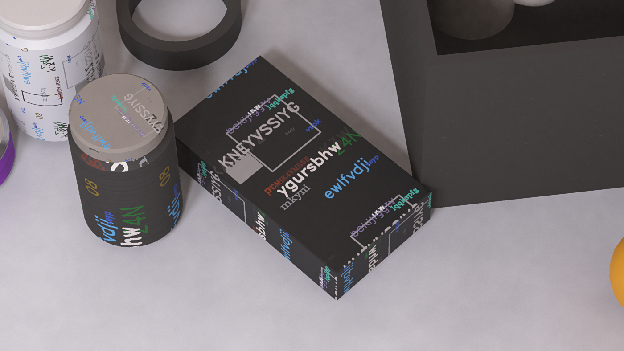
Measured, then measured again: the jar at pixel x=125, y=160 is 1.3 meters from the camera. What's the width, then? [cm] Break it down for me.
Distance = 130.0 cm, as given
Edges: (74, 170), (176, 150)
Apparent size = √((176 − 74)² + (170 − 150)²) = 104 px
Focal length ≈ 1910 px
True size = distance × apparent size / focal length = 130.0 × 104 / 1910 = 7.1 cm
